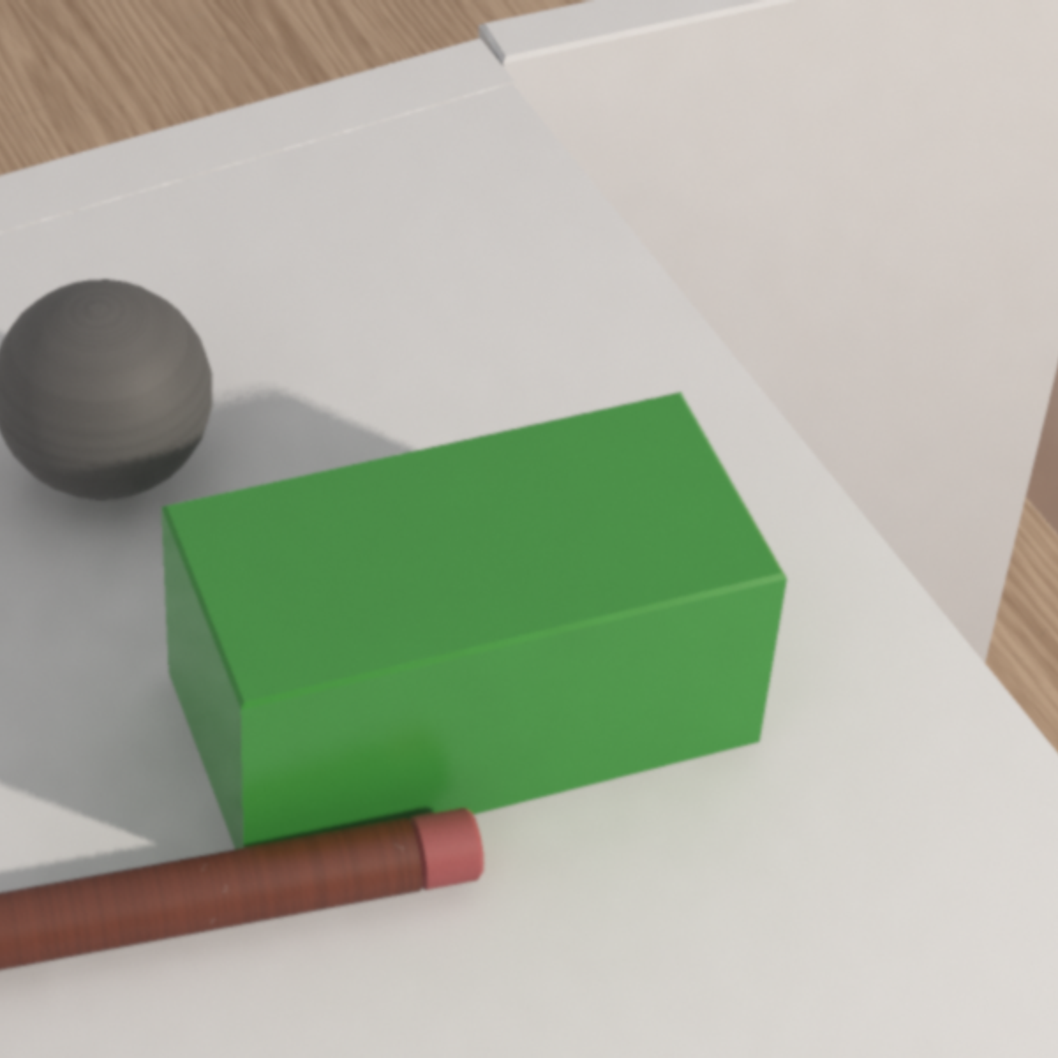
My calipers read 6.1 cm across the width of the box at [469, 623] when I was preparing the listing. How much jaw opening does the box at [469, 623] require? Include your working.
Real size = 6.1 cm (your figure)
No estimate is needed, so the answer is 6.1 cm.
